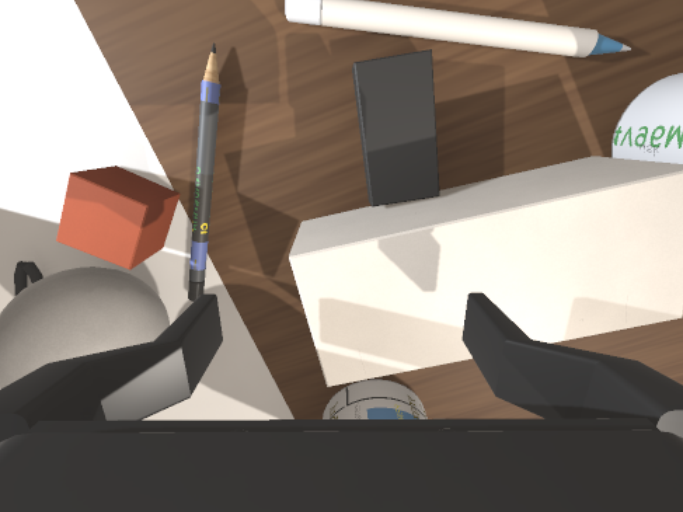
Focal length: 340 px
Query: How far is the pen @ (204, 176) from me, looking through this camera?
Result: 159 millimetres
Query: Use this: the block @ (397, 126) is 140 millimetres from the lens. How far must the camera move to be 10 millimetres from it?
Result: 130 millimetres
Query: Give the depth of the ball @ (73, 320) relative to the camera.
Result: 128 millimetres
